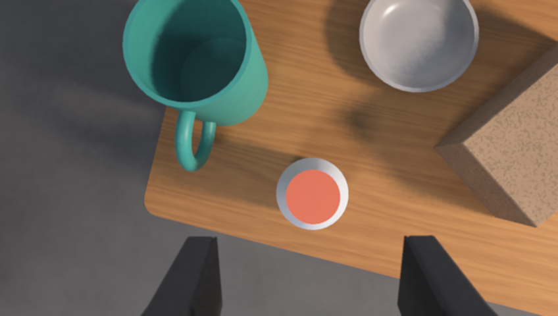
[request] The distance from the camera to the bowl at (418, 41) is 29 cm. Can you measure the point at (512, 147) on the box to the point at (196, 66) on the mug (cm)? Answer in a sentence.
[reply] The straight-line distance between the point at (512, 147) on the box and the point at (196, 66) on the mug is 21.9 centimetres.
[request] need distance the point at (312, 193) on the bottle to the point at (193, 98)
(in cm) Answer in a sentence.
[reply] The distance from the point at (312, 193) on the bottle to the point at (193, 98) is 14 centimetres.
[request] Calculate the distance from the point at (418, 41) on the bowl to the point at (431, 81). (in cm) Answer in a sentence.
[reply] A string stretched from the point at (418, 41) on the bowl to the point at (431, 81) would measure 3.2 centimetres.
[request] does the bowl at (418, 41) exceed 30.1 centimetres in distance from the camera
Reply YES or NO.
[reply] NO
